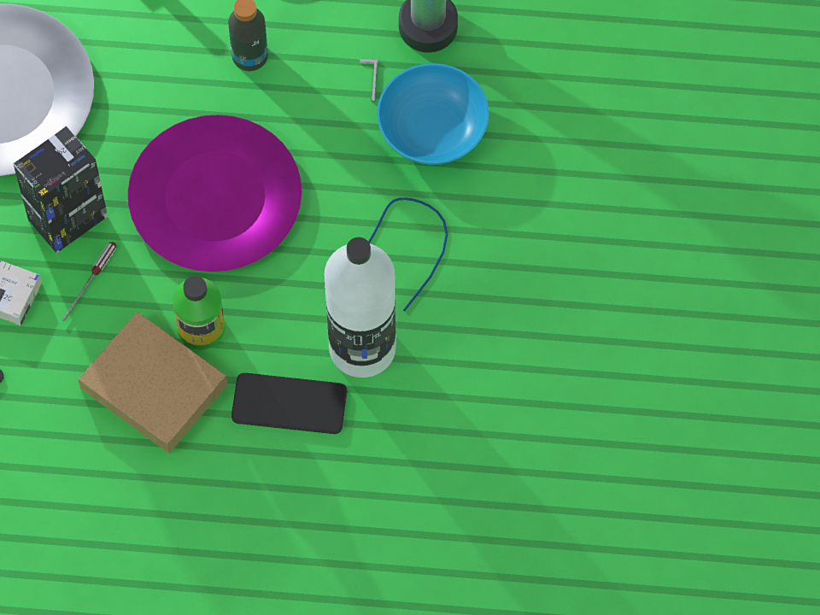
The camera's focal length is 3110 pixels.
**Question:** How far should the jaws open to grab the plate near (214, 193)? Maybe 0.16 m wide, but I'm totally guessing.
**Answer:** 0.23 m

